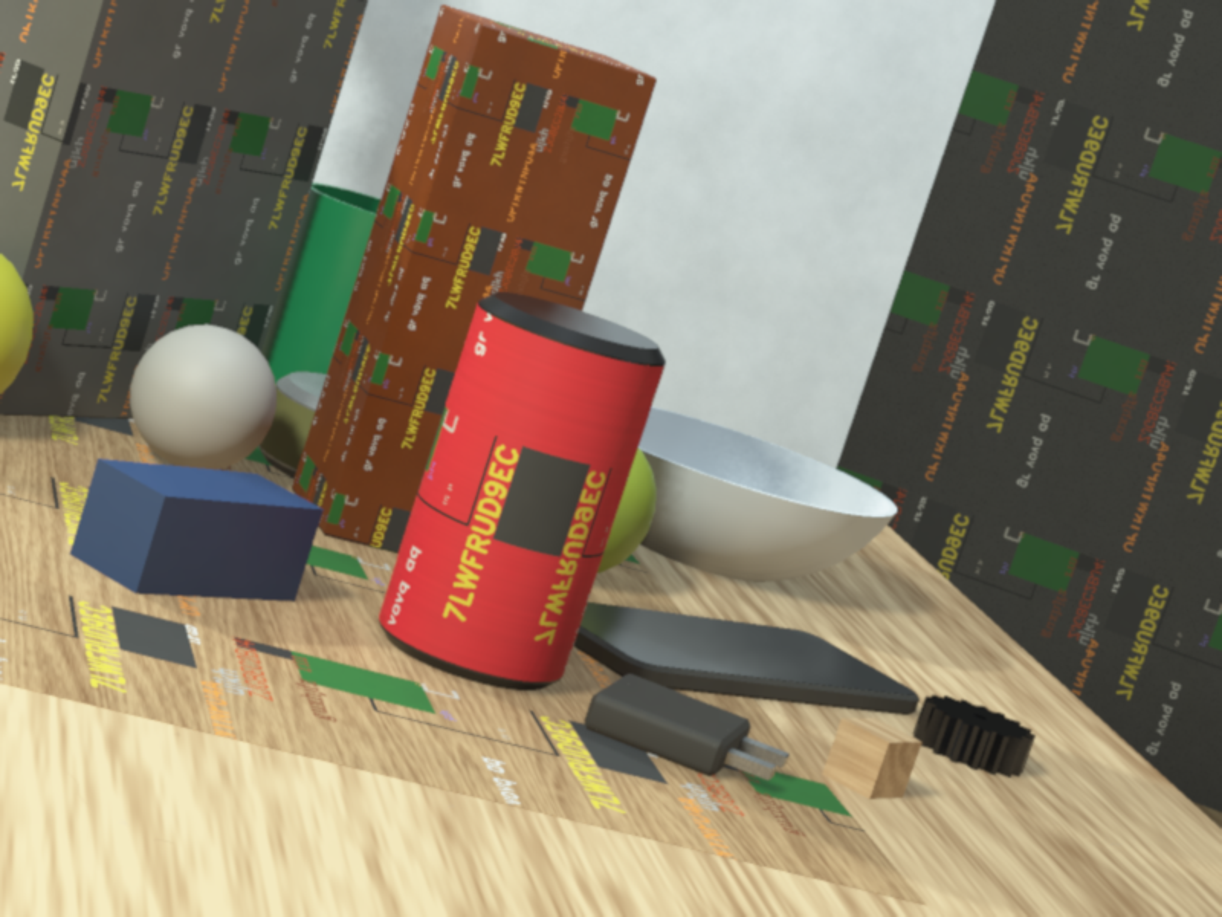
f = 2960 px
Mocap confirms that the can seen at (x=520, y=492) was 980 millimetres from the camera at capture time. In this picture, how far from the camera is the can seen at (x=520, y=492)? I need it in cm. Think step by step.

Distance from the camera = 98.0 cm (from the question)
No estimate is needed, so the answer is 98.0 cm.
